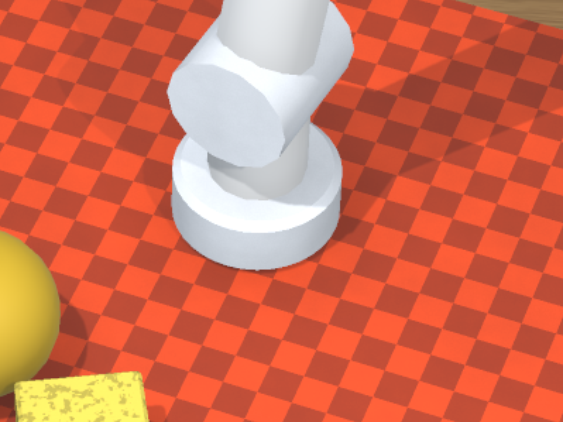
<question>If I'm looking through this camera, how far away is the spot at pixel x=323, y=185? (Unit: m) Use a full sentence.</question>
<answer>The camera is separated from the spot at pixel x=323, y=185 by 1.79 metres.</answer>
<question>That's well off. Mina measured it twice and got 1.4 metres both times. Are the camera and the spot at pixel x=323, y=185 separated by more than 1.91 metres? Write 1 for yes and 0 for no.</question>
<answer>0</answer>
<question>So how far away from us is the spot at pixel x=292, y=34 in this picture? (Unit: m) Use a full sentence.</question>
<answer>Along the camera's viewing axis, the spot at pixel x=292, y=34 is 1.33 metres out.</answer>
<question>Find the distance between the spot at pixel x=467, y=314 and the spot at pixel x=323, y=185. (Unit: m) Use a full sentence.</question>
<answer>The Euclidean distance from the spot at pixel x=467, y=314 to the spot at pixel x=323, y=185 measures 0.07 metres.</answer>
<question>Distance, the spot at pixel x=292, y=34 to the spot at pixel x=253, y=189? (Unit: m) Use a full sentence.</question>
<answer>The spot at pixel x=292, y=34 and the spot at pixel x=253, y=189 are 0.09 metres apart.</answer>
